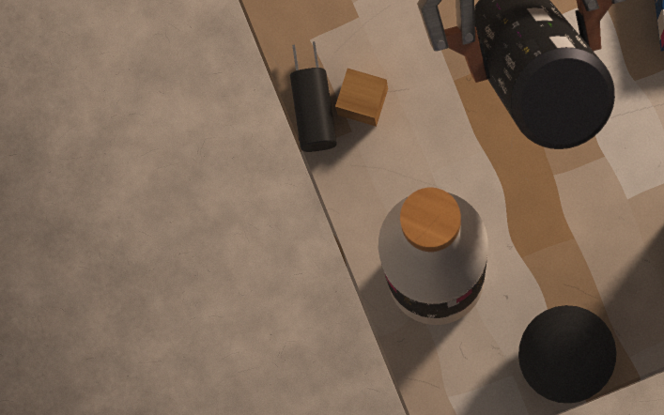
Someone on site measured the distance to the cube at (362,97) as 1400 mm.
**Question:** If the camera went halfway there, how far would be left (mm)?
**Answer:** 700 mm.

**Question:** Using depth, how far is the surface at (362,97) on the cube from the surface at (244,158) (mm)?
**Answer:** 1127 mm.

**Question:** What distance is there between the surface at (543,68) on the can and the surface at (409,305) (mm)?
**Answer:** 261 mm.

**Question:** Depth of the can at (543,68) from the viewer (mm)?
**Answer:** 1117 mm.

